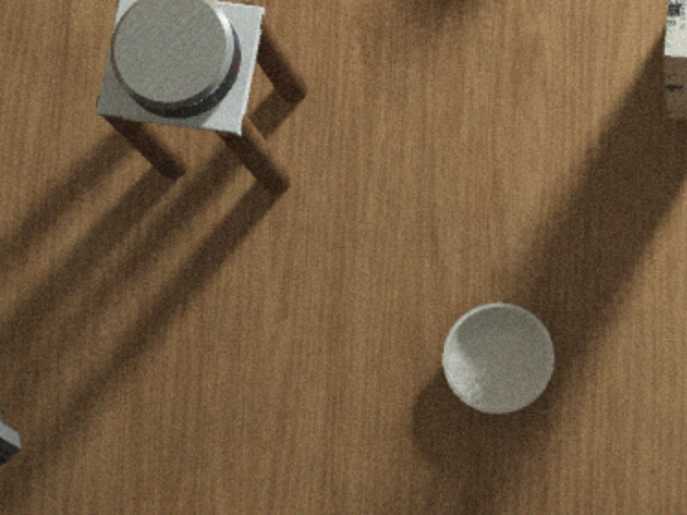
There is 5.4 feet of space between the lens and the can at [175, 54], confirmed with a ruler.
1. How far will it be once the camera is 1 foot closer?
4.4 feet.
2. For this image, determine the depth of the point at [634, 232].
5.9 feet.
